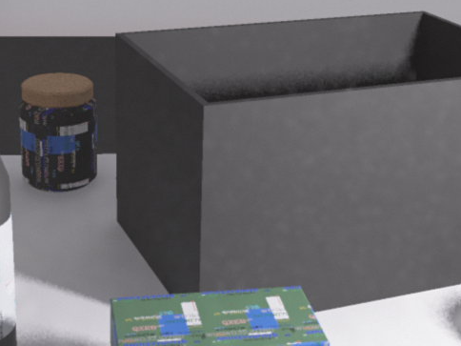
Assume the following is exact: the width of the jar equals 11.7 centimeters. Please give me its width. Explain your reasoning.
True size = 11.7 cm (given)
There's nothing to calculate: the width is 11.7 cm.
